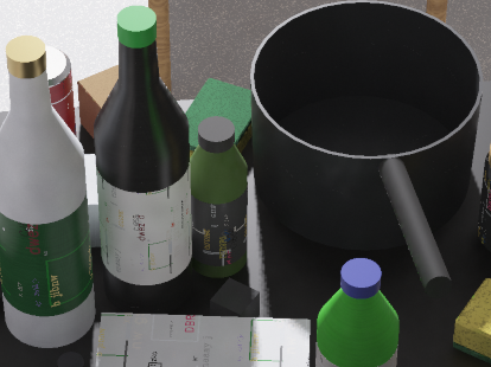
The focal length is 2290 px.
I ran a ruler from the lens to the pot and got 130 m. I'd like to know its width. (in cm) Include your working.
130 m can't be right, so I'll go by the picture.
Distance ~ 196.3 cm
Endpoints: (252, 127), (473, 158)
Size in the image = sqrt((473 - 252)**2 + (158 - 127)**2) = 223 px
Actual size = distance * size in the image / focal length = 196.3 * 223 / 2290 = 19.1 cm
